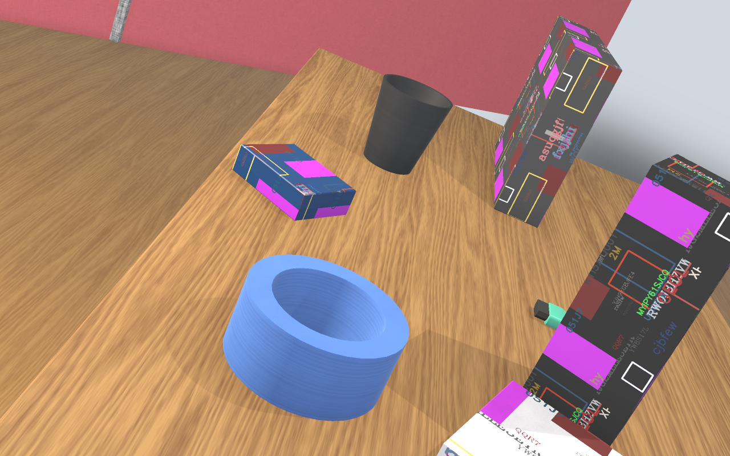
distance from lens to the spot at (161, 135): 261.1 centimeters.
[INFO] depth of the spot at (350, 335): 47 centimeters
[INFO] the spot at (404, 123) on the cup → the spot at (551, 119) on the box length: 13.3 centimeters
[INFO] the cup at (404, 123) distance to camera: 74.1 centimeters
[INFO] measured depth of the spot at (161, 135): 261.1 centimeters
